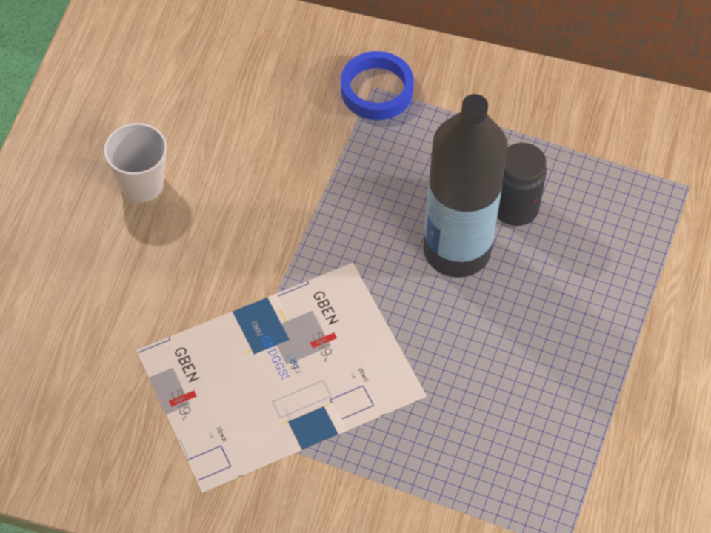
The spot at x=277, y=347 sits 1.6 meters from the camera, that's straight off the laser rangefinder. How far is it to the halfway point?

That would be 0.8 meters.

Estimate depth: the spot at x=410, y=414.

Relative to the camera, the spot at x=410, y=414 sits at a depth of 1.57 meters.

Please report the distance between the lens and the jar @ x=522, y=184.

The depth of the jar @ x=522, y=184 is 1.61 meters.

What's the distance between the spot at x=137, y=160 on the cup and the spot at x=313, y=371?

A straight line from the spot at x=137, y=160 on the cup to the spot at x=313, y=371 would be 0.29 meters long.

